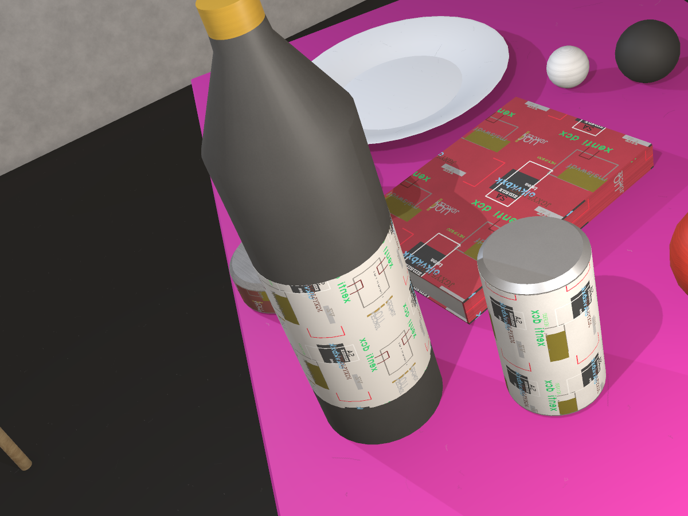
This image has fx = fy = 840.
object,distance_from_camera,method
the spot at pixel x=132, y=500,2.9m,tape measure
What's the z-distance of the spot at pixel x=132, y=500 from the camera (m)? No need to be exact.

2.9

